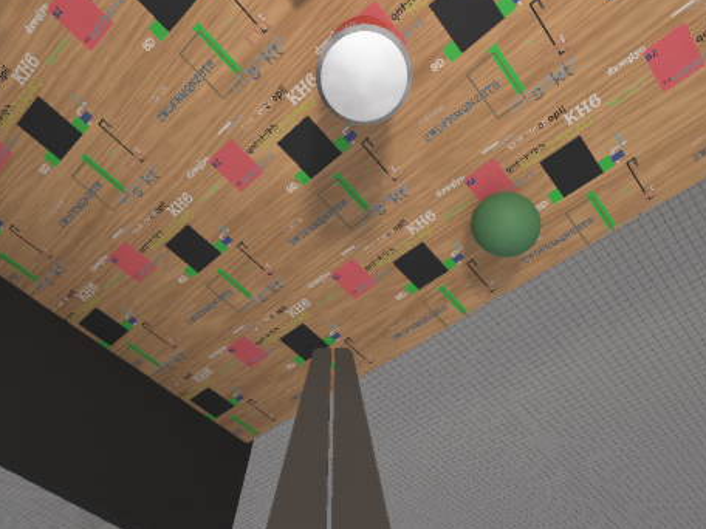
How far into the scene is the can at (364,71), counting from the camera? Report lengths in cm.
27.5
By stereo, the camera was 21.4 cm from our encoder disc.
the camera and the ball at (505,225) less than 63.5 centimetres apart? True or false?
True
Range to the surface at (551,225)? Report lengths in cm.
47.4
